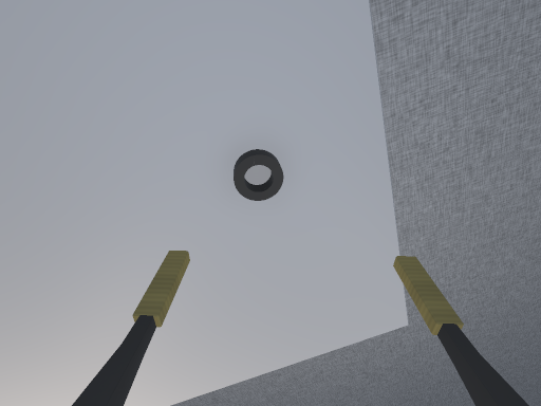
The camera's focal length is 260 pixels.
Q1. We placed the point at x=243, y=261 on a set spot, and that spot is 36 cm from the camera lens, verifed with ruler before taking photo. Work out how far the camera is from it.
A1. From what you told me, 36 cm.

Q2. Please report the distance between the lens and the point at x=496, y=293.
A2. That's 160.6 cm.

